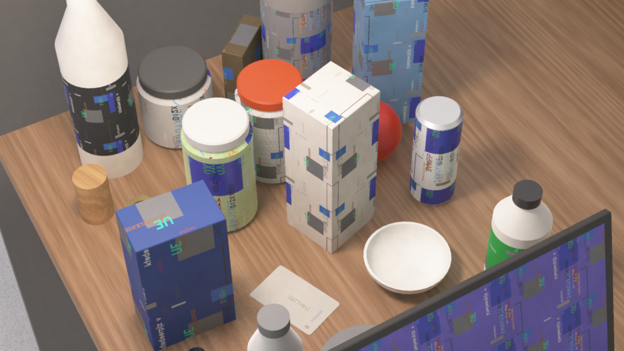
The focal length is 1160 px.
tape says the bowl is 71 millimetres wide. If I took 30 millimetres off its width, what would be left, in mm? 41 millimetres
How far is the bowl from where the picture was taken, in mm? 967 millimetres
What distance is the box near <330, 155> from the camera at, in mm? 885 millimetres
